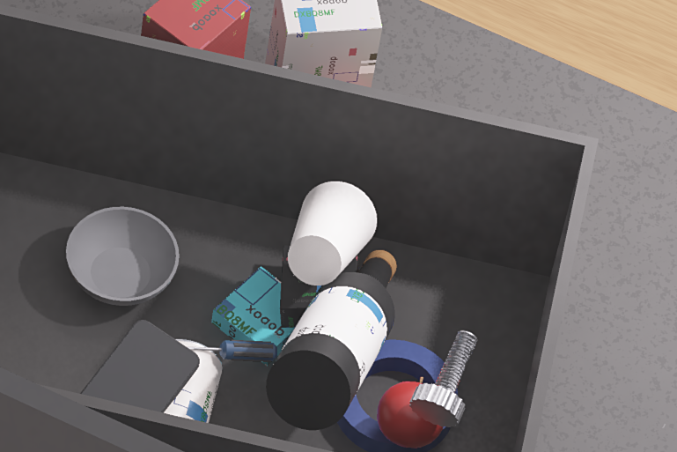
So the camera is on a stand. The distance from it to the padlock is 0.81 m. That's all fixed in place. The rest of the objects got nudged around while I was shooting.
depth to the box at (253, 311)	3.94 m.
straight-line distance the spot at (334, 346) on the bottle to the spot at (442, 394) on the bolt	0.14 m.
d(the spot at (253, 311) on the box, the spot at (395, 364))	0.14 m.
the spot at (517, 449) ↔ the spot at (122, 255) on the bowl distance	0.44 m.
